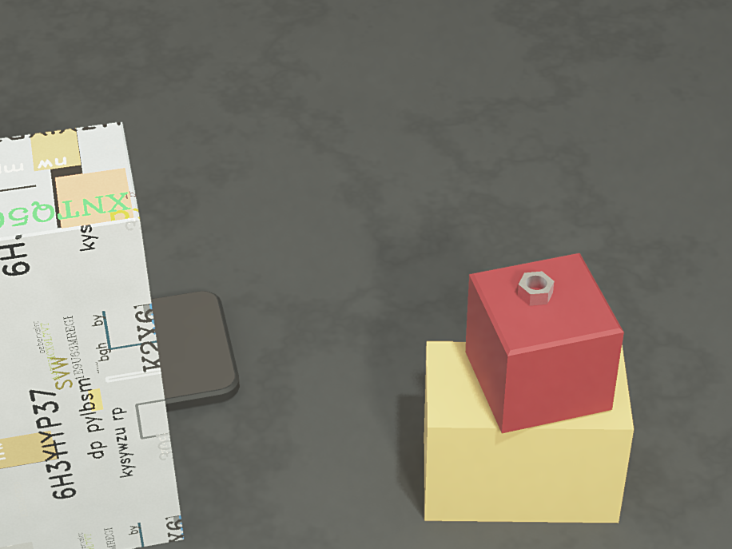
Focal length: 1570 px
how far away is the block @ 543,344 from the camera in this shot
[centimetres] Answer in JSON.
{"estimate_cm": 62.6}
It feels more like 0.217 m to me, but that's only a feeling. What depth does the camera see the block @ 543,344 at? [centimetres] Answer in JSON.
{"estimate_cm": 62.6}
